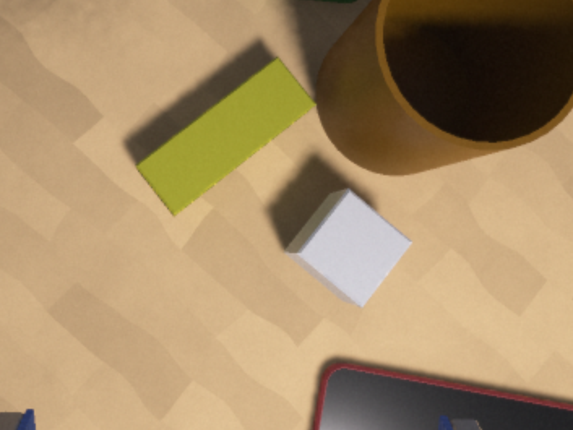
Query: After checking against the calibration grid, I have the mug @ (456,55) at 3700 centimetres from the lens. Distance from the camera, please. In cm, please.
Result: 3700 centimetres can't be right. It looks like about 38.4 centimetres.
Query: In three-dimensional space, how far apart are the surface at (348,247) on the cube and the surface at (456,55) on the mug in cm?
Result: About 13 centimetres.
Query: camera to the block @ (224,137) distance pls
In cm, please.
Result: About 34.1 centimetres.
